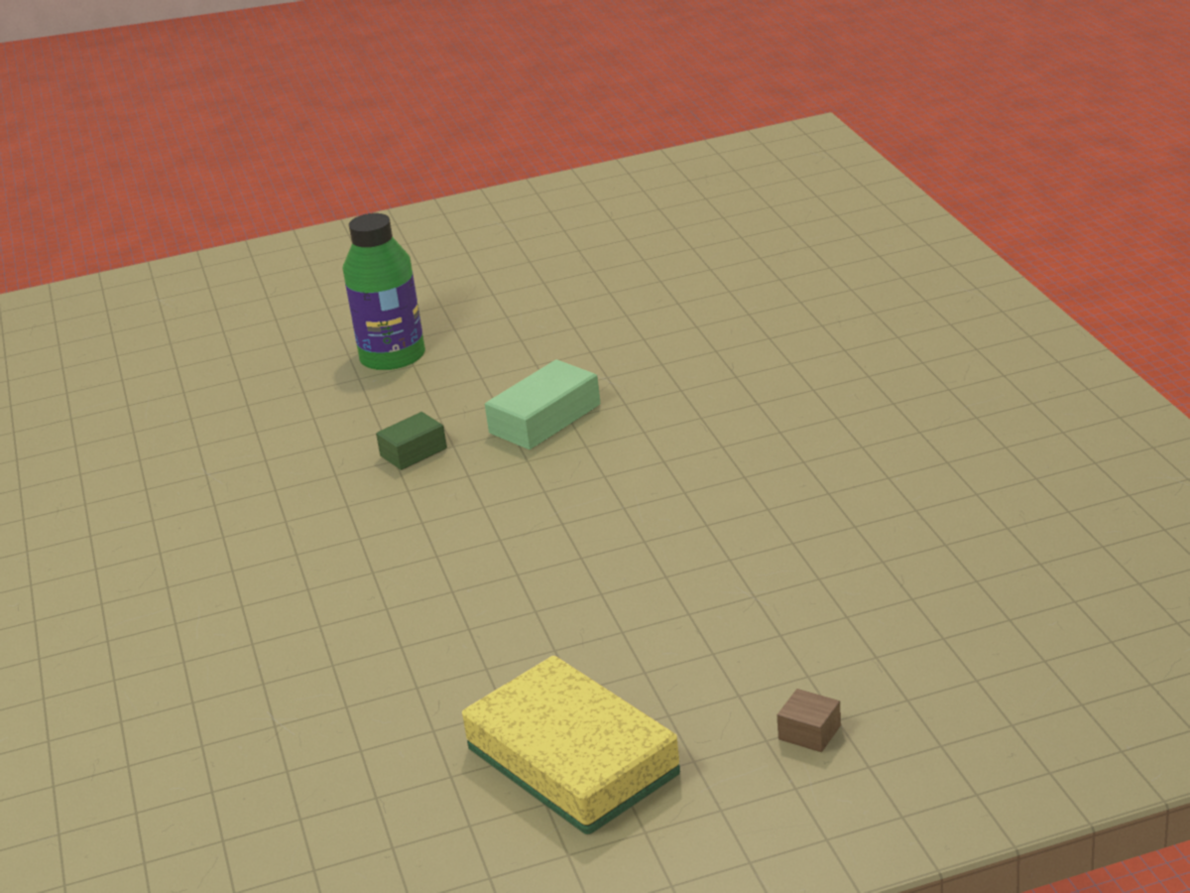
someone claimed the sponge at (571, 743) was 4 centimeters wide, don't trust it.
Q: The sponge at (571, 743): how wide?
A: 7 centimeters
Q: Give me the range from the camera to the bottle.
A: 142 centimeters
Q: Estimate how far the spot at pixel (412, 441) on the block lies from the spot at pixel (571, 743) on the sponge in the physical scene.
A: 35 centimeters
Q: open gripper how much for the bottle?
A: 5 centimeters
